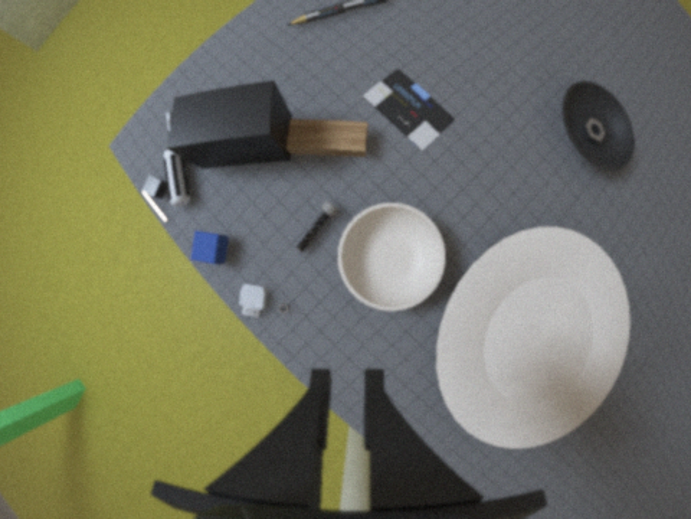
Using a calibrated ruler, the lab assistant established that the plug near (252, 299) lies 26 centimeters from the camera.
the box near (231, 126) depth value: 21 centimeters
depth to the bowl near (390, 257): 26 centimeters
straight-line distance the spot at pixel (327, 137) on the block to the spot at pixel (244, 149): 7 centimeters
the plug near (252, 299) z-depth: 26 centimeters
